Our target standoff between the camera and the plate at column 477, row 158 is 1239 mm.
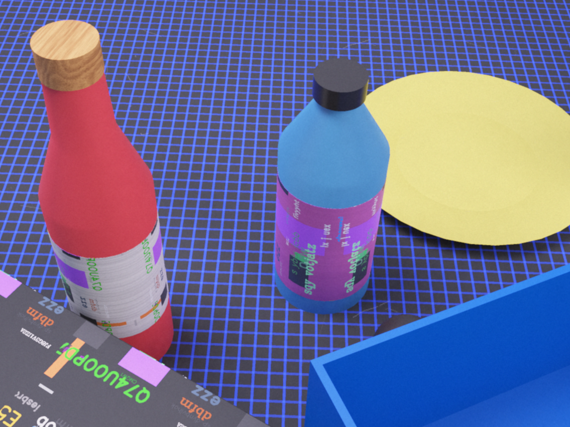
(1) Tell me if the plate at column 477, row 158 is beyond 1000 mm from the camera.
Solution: no
